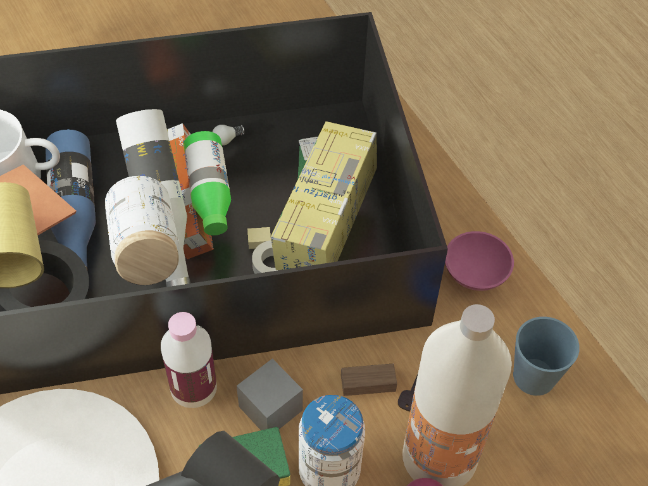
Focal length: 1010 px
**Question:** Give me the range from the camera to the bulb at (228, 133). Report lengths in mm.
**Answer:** 1427

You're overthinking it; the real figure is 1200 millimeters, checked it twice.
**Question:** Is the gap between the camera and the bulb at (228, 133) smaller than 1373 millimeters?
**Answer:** yes

